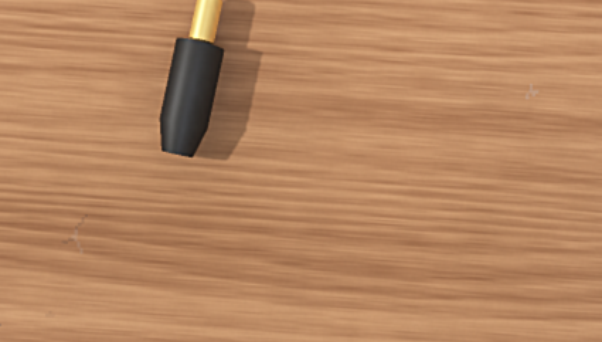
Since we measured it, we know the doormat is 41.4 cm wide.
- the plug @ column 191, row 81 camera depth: 18.8 cm
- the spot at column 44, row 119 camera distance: 20.1 cm
